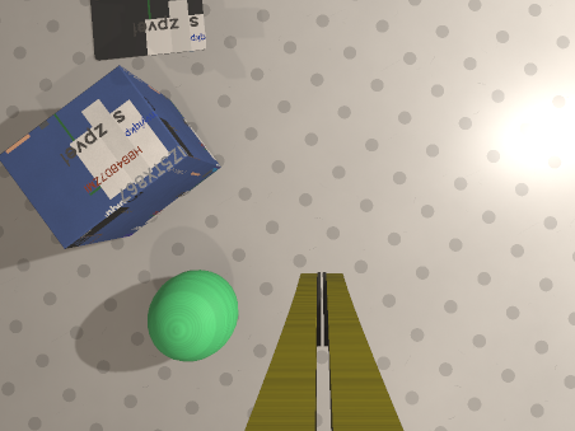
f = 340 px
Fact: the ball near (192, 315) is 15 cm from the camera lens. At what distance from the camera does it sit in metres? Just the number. 0.15
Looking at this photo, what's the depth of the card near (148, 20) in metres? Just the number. 0.184
